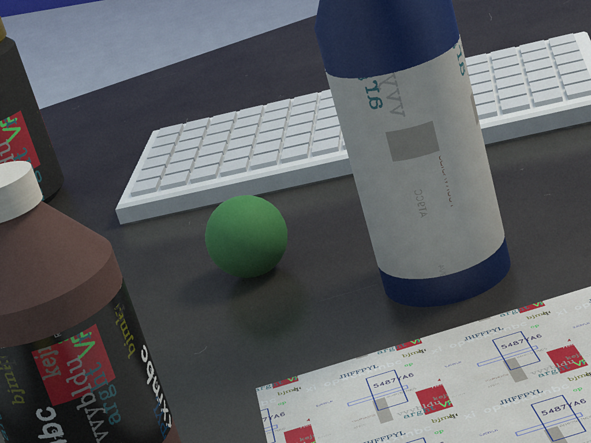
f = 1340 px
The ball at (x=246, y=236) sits 26.5 inches from the camera.
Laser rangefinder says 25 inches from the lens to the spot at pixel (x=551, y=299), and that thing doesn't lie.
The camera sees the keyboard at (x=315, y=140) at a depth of 34.2 inches.
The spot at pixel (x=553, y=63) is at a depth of 35 inches.
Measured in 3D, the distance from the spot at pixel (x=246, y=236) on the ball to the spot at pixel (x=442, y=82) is 6.1 inches.
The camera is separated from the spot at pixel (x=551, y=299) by 25 inches.
